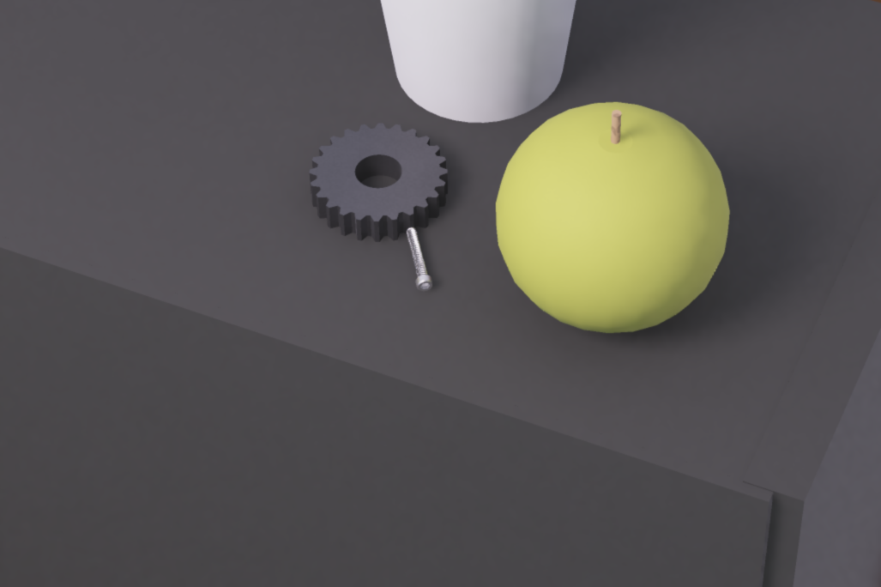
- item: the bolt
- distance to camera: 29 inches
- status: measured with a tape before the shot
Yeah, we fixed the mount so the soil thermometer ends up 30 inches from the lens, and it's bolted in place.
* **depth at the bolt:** 29 inches
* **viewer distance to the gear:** 29 inches
